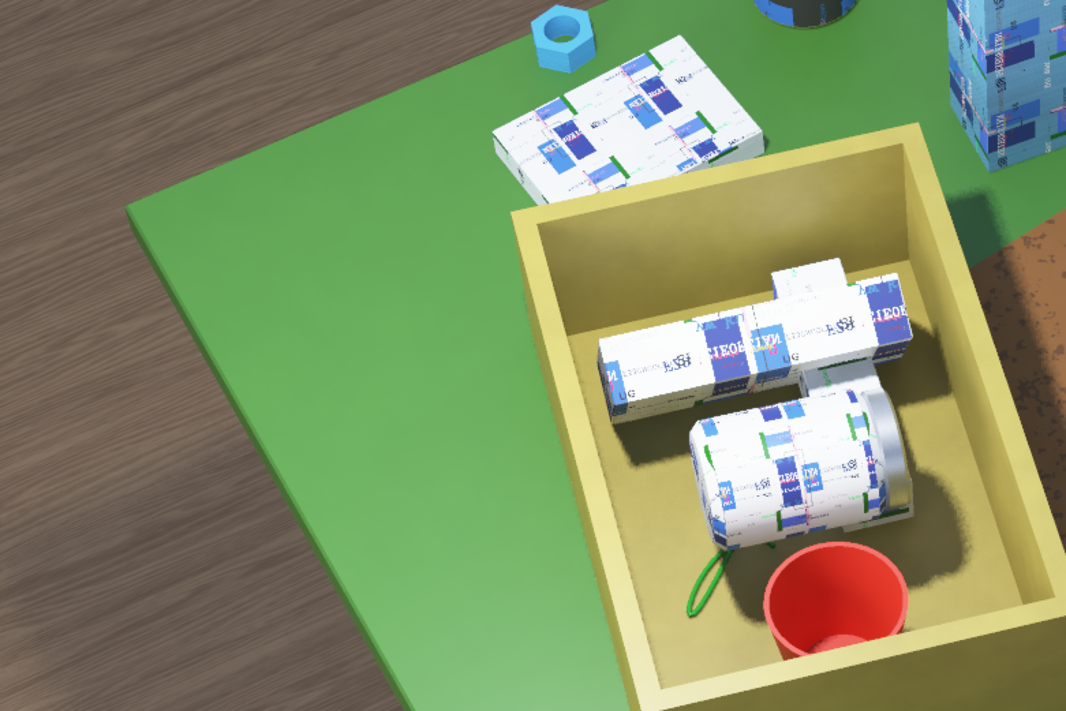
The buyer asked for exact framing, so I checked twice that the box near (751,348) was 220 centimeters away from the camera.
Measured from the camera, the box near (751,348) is 220 centimeters away.
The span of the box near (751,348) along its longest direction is 16 centimeters.
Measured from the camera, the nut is 242 centimeters away.
